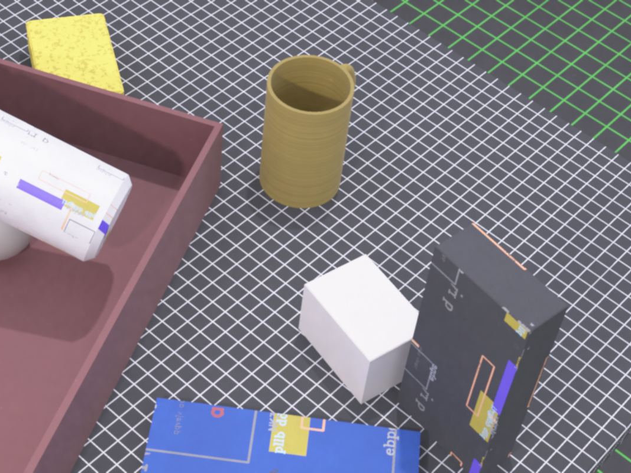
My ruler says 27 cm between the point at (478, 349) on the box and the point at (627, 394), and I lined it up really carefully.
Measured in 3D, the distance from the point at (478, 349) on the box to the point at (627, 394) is 27 cm.
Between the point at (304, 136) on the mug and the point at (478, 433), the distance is 37.2 cm.
